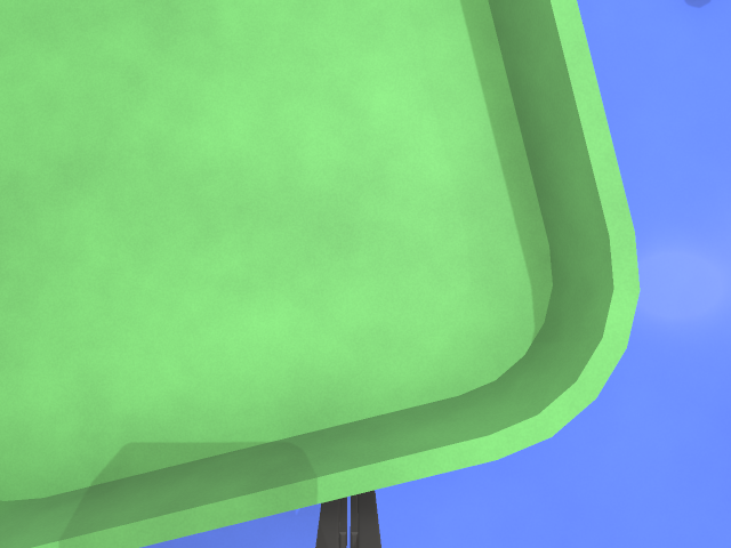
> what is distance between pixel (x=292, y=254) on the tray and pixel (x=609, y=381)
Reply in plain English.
That's roughly 133 millimeters.
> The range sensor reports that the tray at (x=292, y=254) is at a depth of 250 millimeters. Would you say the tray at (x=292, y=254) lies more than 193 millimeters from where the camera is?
Yes.
